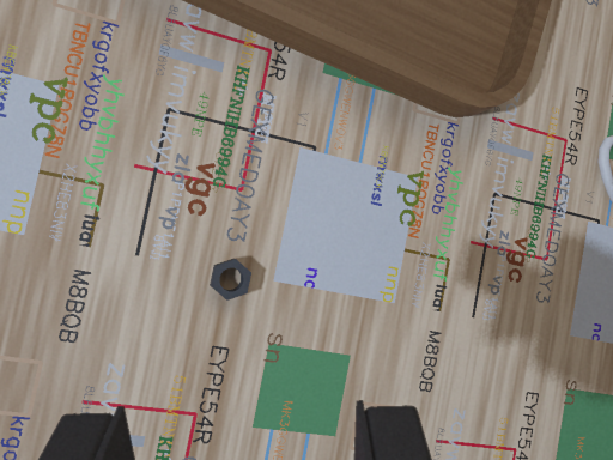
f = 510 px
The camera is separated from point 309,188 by 29 cm.
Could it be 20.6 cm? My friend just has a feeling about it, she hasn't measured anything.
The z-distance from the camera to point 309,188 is 29 cm.
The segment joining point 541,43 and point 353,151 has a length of 15 cm.
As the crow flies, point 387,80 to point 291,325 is 14.8 cm.
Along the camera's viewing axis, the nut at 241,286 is 26.9 cm out.
